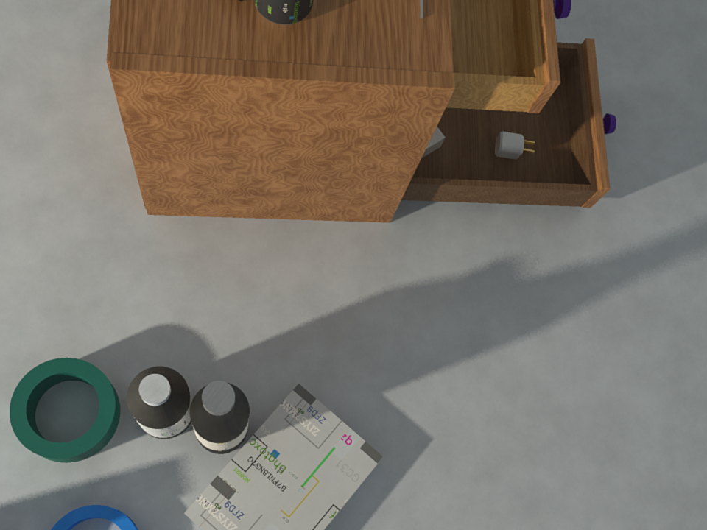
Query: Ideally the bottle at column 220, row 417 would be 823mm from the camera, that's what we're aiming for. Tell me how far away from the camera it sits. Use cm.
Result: Around 85.3 centimetres.
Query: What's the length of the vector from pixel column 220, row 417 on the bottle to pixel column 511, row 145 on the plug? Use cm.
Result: That's roughly 53.6 centimetres.
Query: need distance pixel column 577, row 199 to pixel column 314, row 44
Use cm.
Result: It's about 48.7 centimetres.
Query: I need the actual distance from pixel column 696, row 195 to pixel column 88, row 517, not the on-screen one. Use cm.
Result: It comes to 87.7 centimetres.
